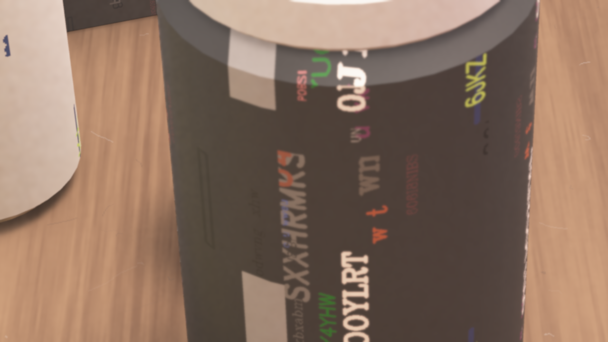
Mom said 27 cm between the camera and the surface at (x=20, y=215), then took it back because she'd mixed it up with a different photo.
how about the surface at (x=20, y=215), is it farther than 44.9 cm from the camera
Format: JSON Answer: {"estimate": true}
